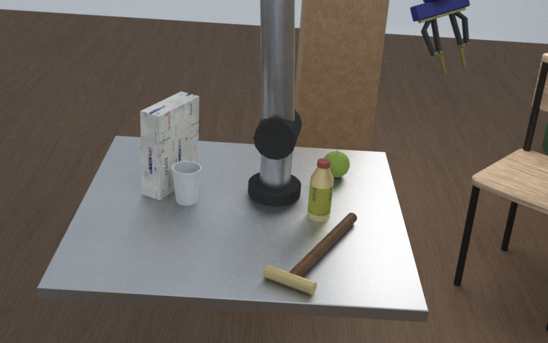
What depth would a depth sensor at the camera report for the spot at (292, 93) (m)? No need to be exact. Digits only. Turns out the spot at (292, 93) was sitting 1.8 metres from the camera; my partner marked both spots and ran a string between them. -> 1.8
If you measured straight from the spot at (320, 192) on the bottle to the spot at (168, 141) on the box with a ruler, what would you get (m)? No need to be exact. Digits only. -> 0.4
